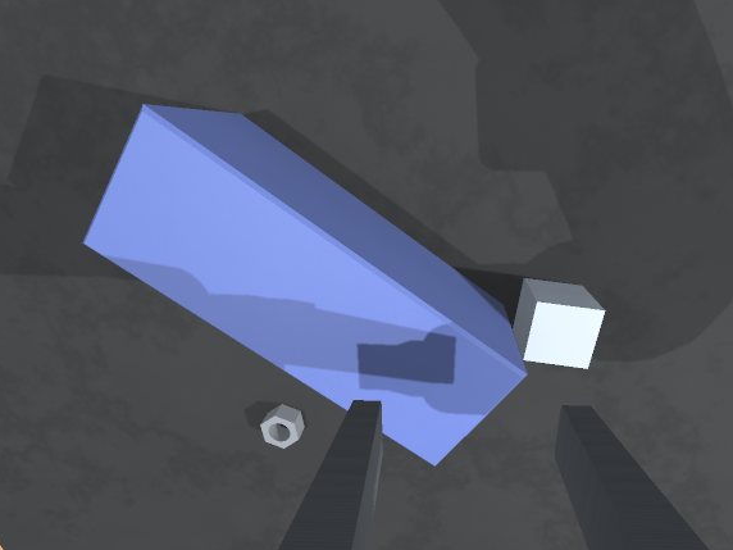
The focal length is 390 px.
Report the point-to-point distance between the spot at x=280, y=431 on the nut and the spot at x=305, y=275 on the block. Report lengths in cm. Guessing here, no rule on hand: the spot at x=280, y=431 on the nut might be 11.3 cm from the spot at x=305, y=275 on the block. ~11.4 cm
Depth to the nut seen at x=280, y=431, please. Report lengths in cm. ~19.3 cm
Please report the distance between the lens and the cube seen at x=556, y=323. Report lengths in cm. ~12.7 cm
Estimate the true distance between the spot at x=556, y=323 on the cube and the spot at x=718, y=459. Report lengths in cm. ~11.8 cm
